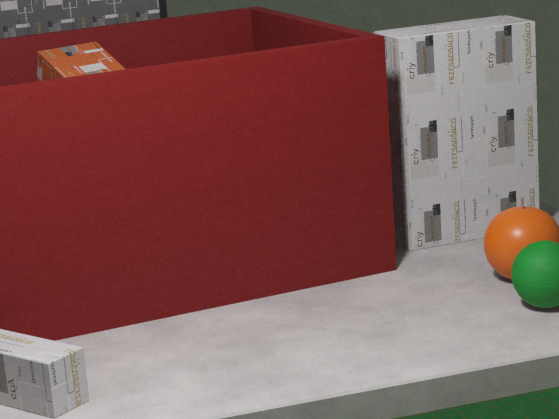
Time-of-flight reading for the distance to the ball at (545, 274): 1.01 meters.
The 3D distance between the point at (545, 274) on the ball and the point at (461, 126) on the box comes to 0.21 meters.
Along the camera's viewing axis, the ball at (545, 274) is 1.01 meters out.
